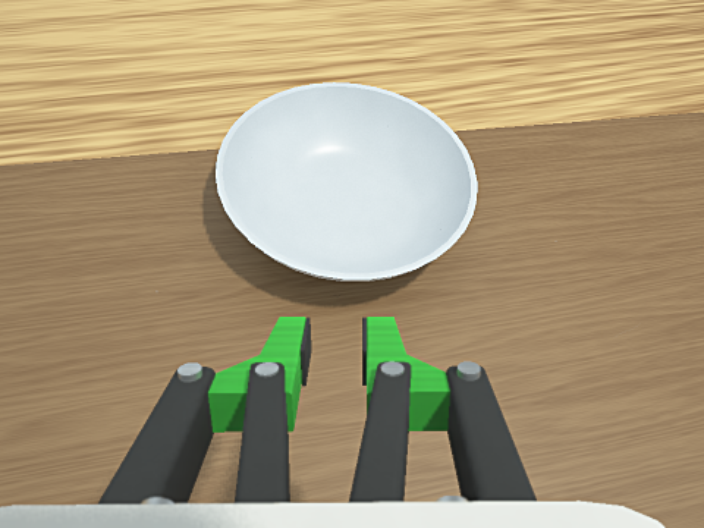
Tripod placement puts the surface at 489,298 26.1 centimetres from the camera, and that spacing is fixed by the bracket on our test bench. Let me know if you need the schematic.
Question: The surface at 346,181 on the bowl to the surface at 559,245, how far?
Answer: 10.5 centimetres

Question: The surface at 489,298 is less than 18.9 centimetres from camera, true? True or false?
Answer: False

